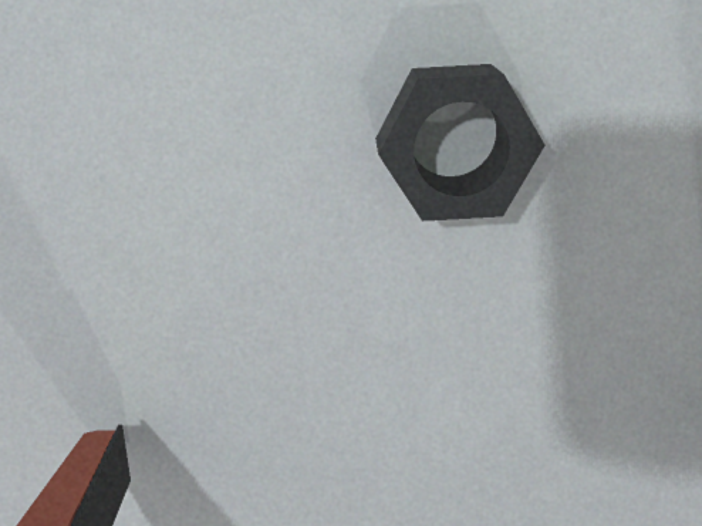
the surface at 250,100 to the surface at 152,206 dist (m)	0.018
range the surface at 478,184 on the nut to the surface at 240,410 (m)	0.045
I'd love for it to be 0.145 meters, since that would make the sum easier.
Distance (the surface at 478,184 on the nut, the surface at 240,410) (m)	0.045
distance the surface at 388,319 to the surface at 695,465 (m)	0.05
